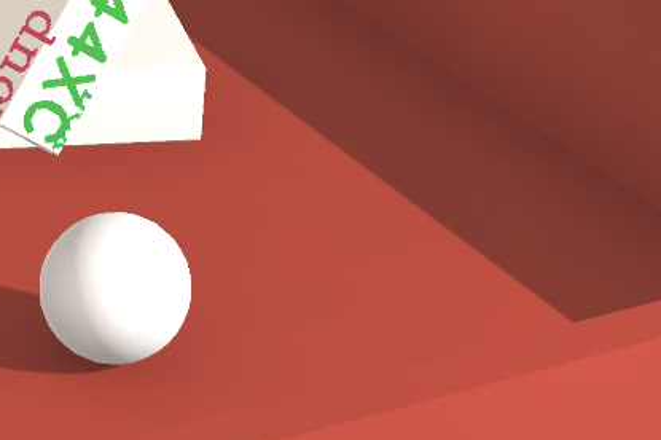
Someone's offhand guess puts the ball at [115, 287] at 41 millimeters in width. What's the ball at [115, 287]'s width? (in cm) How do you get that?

Depth ≈ 56.8 cm
Endpoints: (61, 234), (168, 341)
Apparent size = √((168 − 61)² + (341 − 234)²) = 151 px
Focal length ≈ 2200 px
Real size = depth × apparent size / focal length = 56.8 × 151 / 2200 = 3.9 cm
